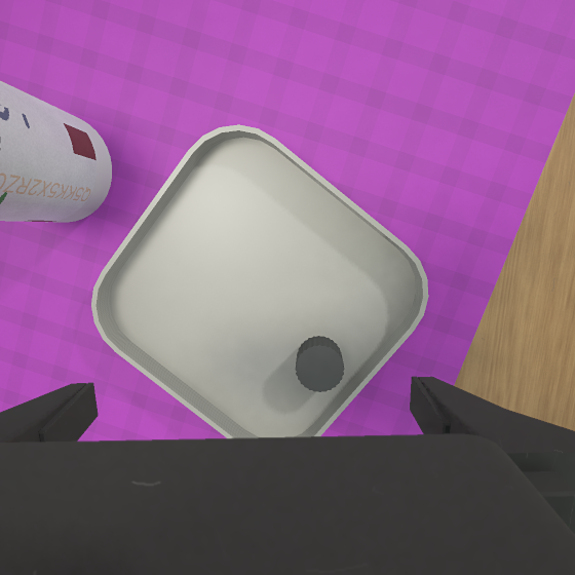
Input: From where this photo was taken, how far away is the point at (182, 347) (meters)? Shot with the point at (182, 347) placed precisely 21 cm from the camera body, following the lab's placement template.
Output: 0.21 meters
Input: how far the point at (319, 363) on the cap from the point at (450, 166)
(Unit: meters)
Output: 0.111 meters
